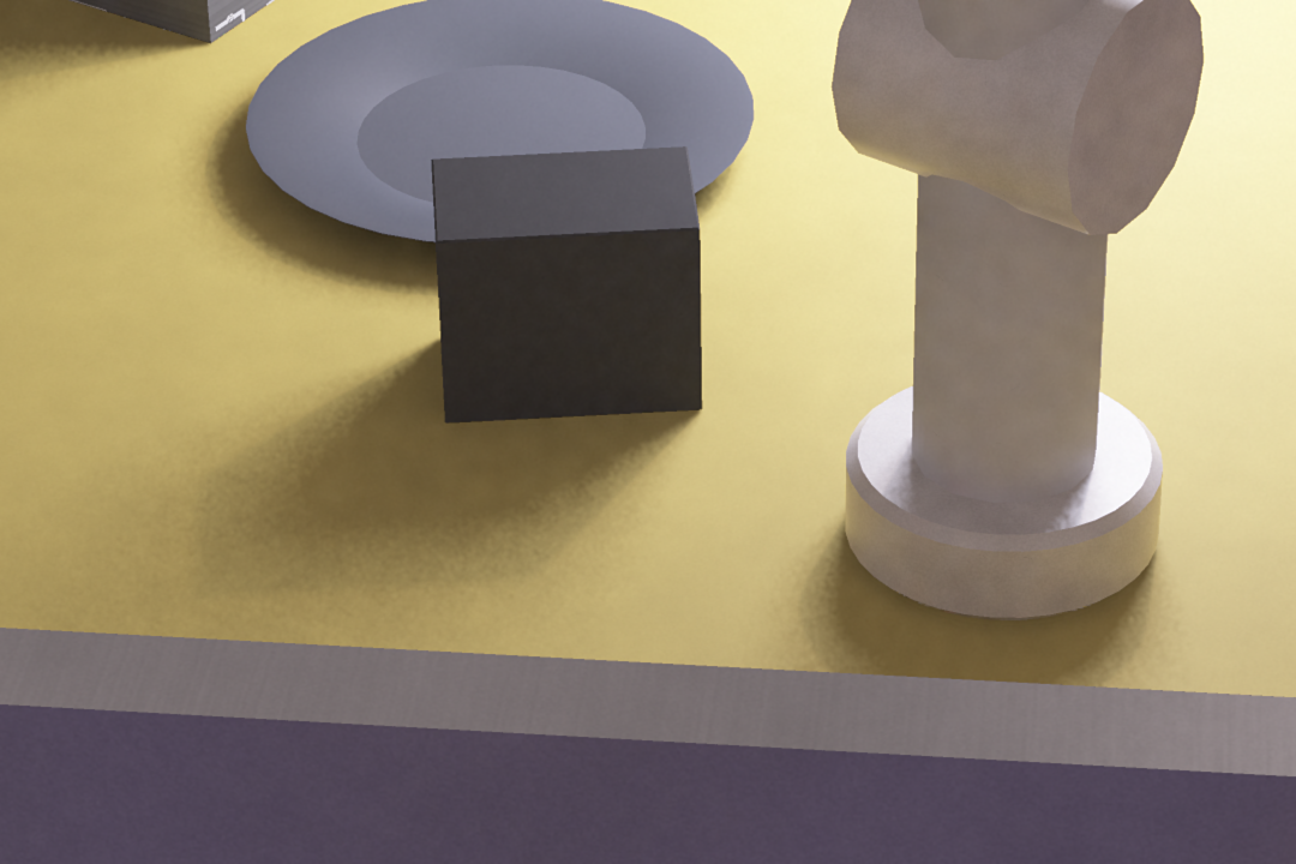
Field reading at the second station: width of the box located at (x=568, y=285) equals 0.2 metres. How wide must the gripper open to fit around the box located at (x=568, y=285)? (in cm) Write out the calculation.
Physical size: about 20.0 cm (given)
So the width is 20.0 cm.
